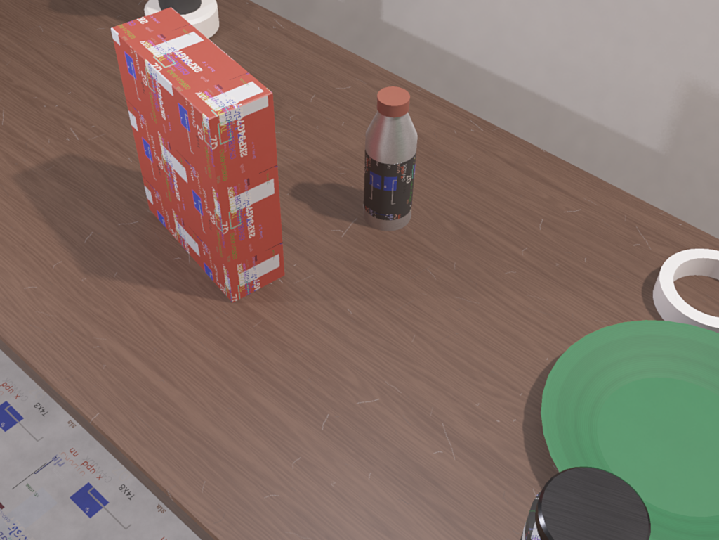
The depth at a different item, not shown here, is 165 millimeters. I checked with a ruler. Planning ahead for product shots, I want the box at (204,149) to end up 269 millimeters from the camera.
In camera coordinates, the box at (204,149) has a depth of 694 millimeters.
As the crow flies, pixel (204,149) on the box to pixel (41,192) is 306 millimeters.
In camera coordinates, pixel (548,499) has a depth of 544 millimeters.
